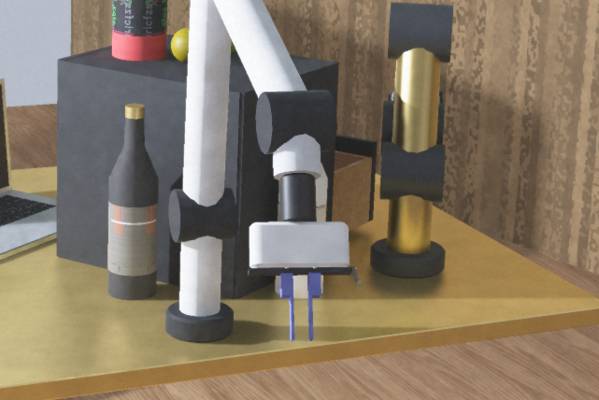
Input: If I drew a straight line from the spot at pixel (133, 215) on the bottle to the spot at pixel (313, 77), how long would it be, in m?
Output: 0.38
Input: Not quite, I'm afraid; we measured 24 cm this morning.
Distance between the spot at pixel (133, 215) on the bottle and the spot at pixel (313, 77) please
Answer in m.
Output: 0.24
